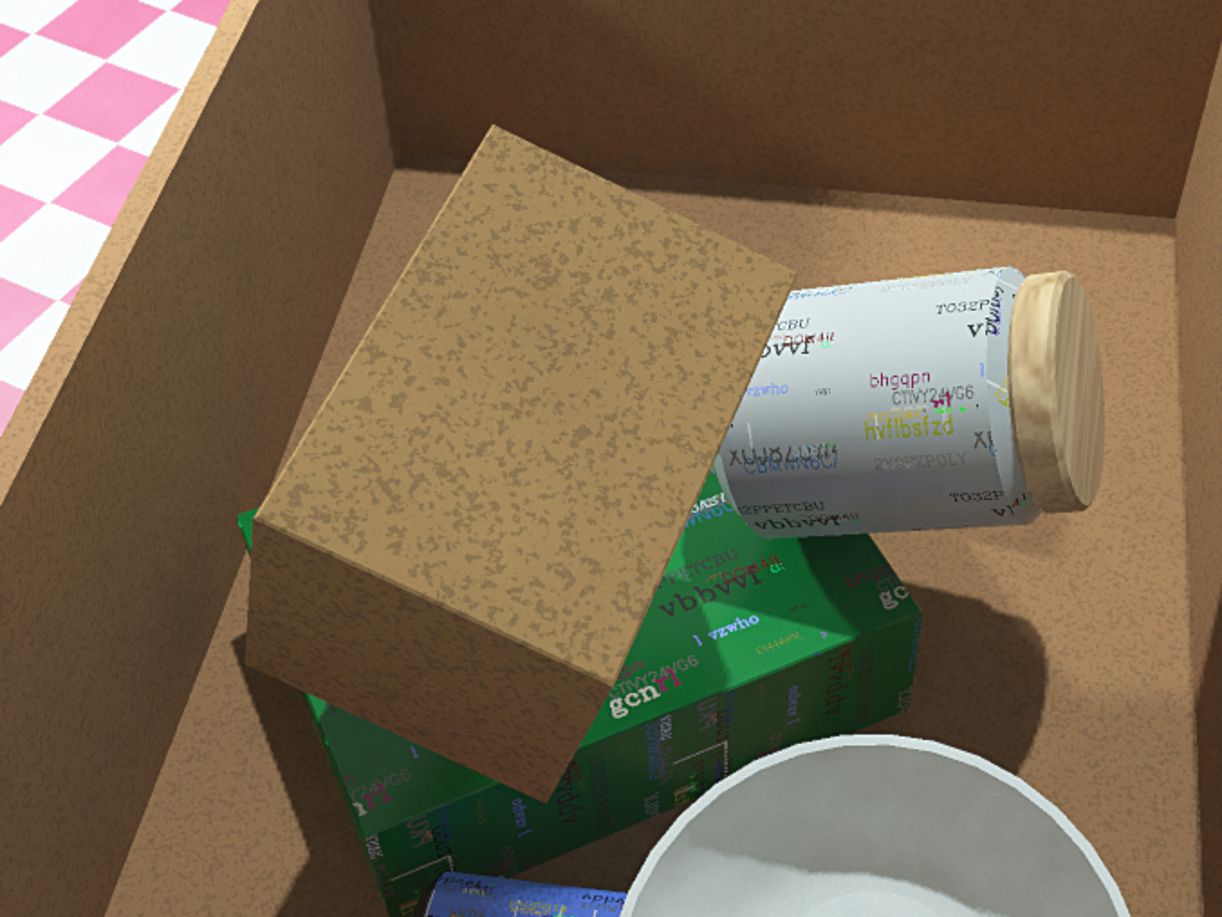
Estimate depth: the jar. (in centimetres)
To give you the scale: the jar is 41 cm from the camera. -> 41
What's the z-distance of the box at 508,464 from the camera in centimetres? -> 33.3
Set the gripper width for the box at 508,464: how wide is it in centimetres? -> 7.2
